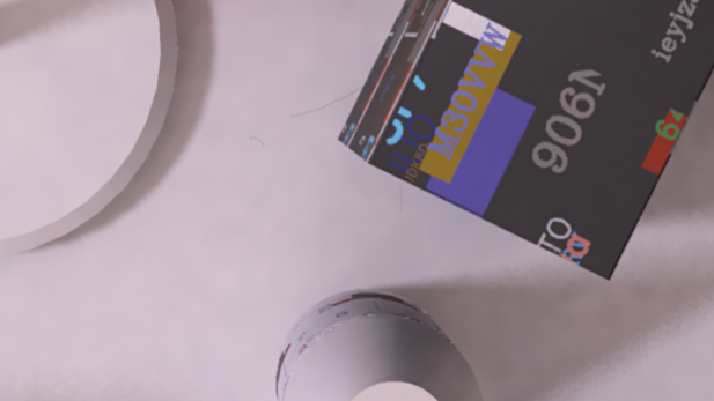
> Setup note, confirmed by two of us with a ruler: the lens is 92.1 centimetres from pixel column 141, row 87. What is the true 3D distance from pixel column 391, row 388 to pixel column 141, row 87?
Straight line: 15 centimetres.
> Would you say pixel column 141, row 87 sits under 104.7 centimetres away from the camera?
yes
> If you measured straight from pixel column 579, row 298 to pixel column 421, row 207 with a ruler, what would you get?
It comes to 4.7 centimetres.
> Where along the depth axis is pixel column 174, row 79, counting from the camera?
92.5 centimetres.
